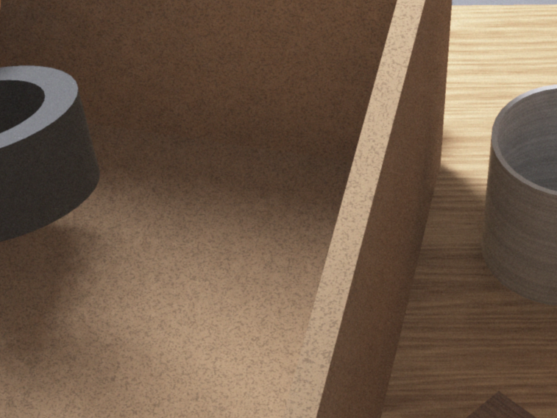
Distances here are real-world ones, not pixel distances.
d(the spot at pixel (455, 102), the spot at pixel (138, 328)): 26.1 cm
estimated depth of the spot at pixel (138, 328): 122.7 cm
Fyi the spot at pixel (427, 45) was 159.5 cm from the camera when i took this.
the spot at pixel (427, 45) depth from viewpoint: 159.5 cm
